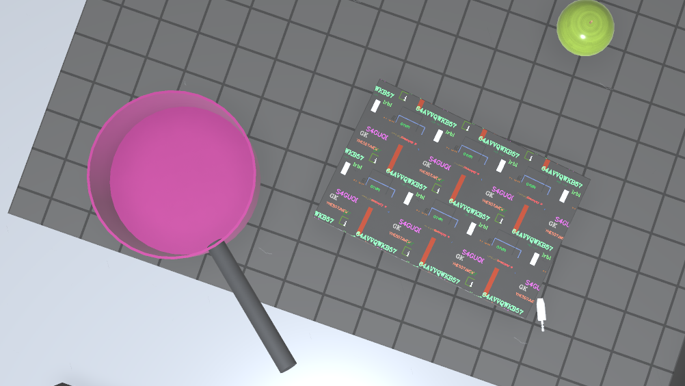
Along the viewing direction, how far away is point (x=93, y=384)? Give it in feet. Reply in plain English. Its depth is about 8 feet.
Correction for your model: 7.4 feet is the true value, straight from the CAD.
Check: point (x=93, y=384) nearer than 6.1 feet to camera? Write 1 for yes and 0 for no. 0
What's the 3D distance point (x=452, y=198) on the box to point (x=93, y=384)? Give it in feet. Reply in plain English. It comes to 3.4 feet.
